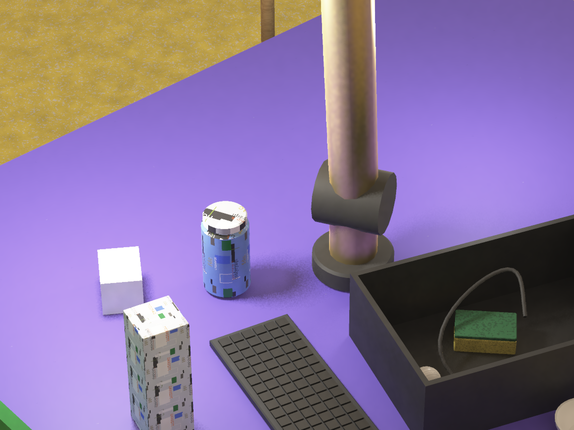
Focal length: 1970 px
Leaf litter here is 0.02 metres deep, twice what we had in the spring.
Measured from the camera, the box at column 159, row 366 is 2.7 metres away.
